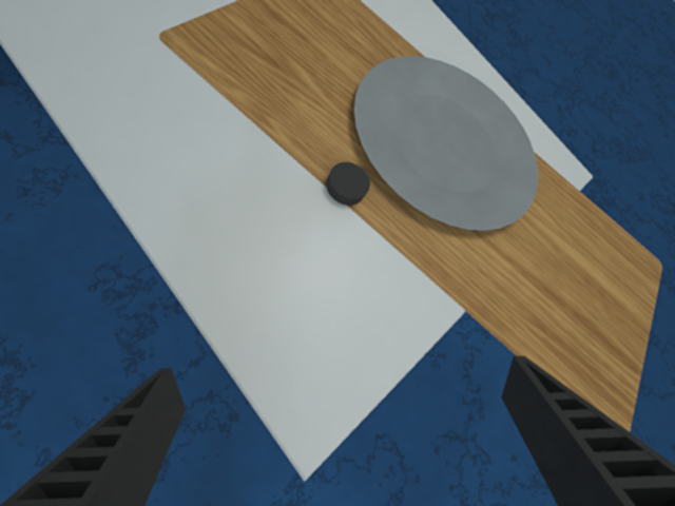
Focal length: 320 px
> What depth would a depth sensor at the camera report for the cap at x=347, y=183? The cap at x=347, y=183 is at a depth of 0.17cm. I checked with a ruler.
About 31.4cm, going by the photo. Is 0.17cm a typo?
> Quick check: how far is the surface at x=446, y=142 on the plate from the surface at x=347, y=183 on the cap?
About 16cm
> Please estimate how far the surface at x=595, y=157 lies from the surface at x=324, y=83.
About 192.4cm
